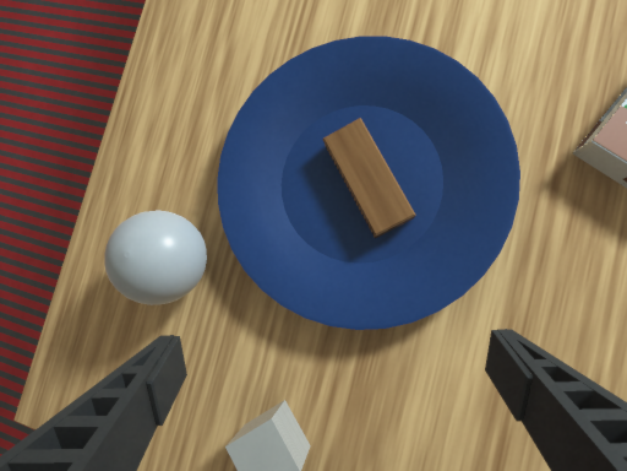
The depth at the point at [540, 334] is 9.5 inches.
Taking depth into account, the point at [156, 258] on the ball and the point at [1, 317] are 45.5 inches apart.
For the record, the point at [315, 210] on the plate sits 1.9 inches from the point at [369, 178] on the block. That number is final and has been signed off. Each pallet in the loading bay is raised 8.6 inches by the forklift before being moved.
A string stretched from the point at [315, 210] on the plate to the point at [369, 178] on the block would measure 1.9 inches.
